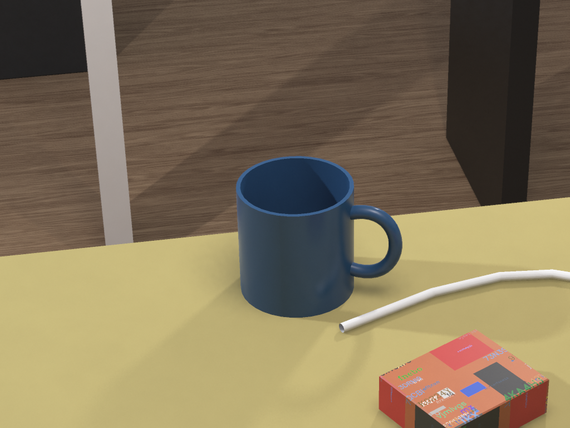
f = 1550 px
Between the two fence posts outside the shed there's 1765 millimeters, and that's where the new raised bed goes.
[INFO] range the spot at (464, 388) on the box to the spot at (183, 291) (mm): 249
